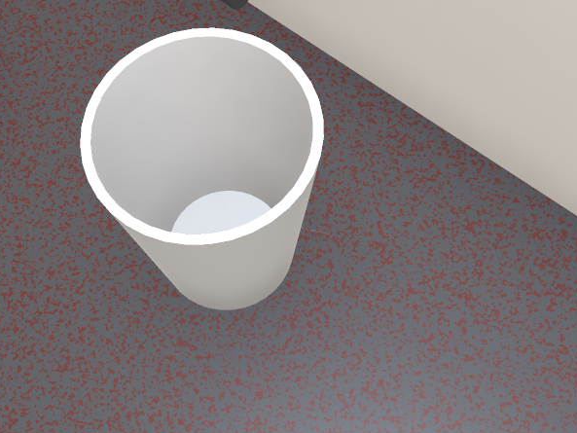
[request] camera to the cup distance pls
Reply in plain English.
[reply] It's about 337 mm away.
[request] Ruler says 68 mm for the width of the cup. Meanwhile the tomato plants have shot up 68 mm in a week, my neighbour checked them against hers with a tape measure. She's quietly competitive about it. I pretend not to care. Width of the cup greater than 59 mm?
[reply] Yes.
